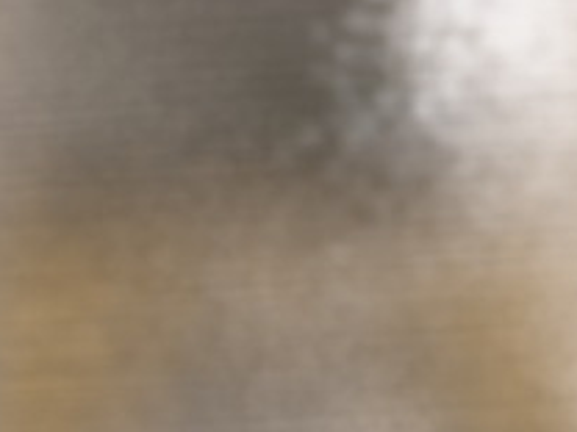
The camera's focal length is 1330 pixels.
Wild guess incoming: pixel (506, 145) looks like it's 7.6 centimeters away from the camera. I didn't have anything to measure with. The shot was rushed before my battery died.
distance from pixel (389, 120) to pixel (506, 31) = 0.8 centimeters
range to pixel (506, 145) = 7.5 centimeters
